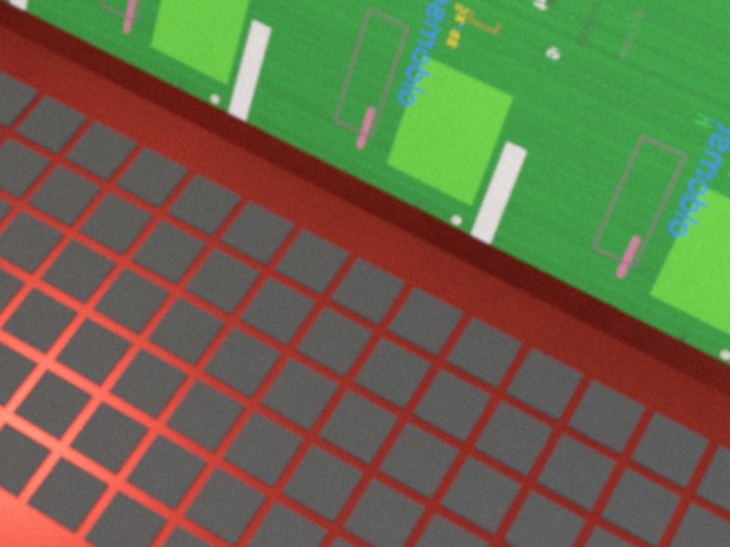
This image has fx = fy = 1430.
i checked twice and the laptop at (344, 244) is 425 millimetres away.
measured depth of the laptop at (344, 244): 425 millimetres
